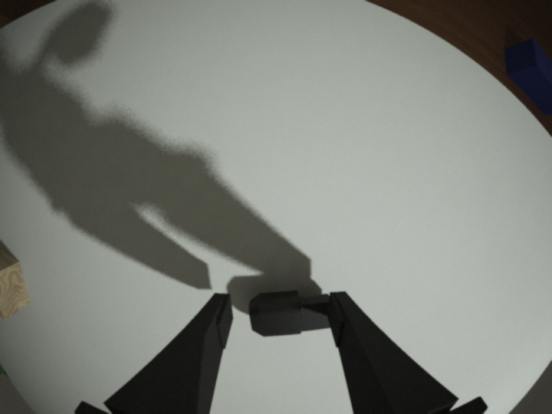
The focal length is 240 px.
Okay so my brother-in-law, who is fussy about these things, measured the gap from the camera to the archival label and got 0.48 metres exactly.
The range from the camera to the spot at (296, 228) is 0.124 metres.
